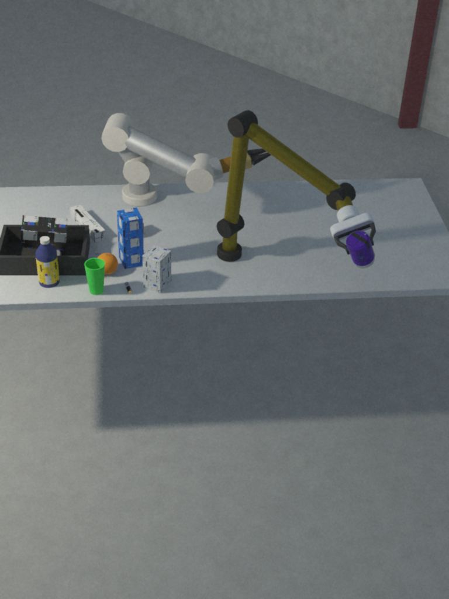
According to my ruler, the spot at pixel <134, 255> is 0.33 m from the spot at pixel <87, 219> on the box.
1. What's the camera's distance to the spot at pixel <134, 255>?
3.55 m.
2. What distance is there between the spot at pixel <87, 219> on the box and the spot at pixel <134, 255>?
0.33 m.
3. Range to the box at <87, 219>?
3.75 m.
